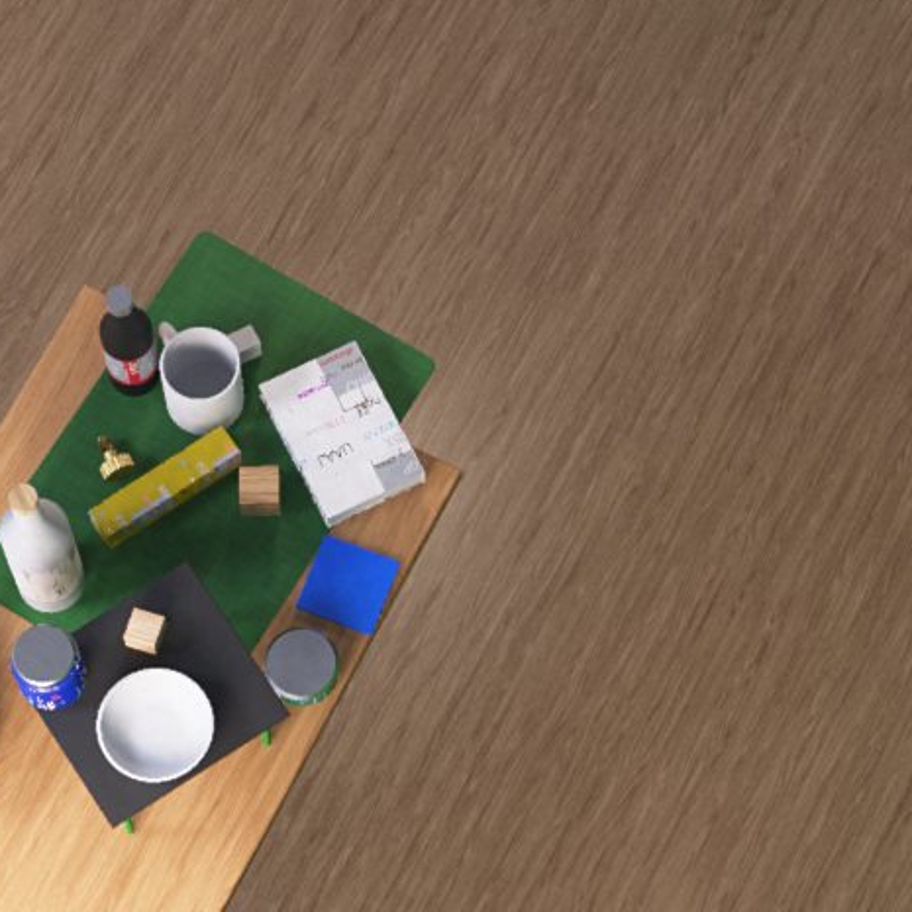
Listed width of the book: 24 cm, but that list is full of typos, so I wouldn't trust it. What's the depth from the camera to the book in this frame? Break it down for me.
True size ~ 12.7 cm
Opposite edges: (292, 459), (390, 408)
Size in pixels = sqrt((390 - 292)**2 + (459 - 408)**2) = 110 px
Focal length ~ 3130 px
Depth = focal length * true size / size in pixels = 3130 * 12.7 / 110 = 361.4 cm
